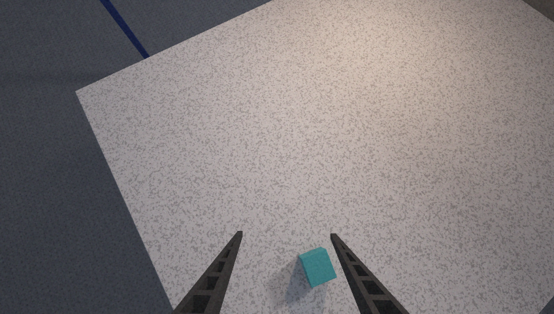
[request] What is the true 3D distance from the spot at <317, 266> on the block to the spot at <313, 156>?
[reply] 19.7 cm
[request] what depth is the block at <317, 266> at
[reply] 31.7 cm
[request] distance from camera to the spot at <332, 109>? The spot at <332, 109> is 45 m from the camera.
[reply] About 45.3 cm, going by the photo. Is 45 m a typo?
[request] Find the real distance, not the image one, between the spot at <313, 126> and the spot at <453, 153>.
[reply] 28.9 cm
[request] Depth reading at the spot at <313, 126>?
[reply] 43.9 cm
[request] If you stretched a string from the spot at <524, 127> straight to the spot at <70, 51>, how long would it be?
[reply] 253.8 cm
